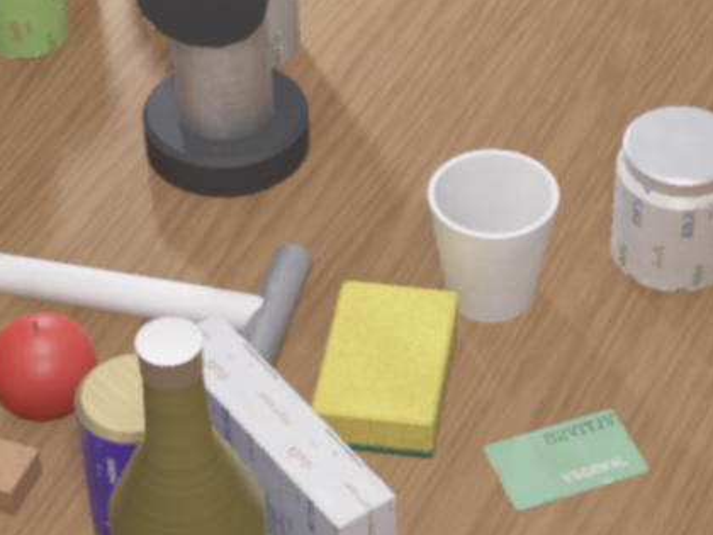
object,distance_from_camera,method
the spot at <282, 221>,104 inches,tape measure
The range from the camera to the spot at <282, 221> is 104 inches.
